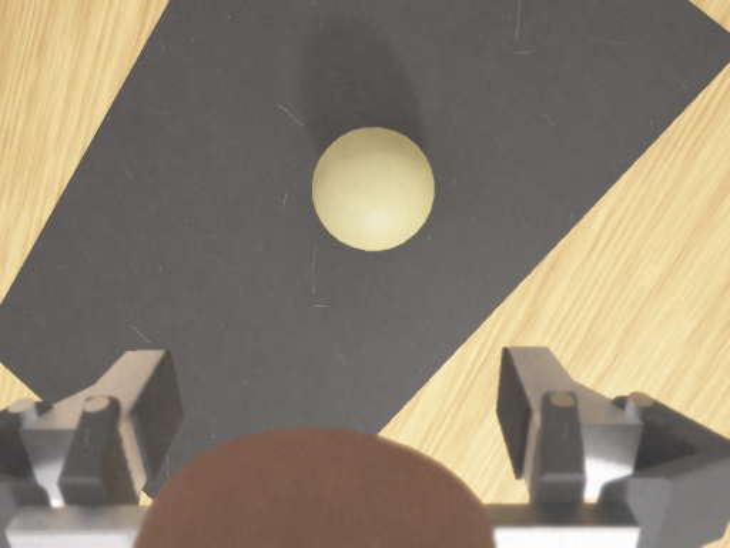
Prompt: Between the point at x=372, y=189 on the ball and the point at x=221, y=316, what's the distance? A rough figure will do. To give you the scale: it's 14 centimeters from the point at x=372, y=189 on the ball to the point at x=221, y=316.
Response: 14 centimeters, as you mentioned.

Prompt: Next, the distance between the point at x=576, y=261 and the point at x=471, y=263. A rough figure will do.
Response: Straight line: 5 centimeters.

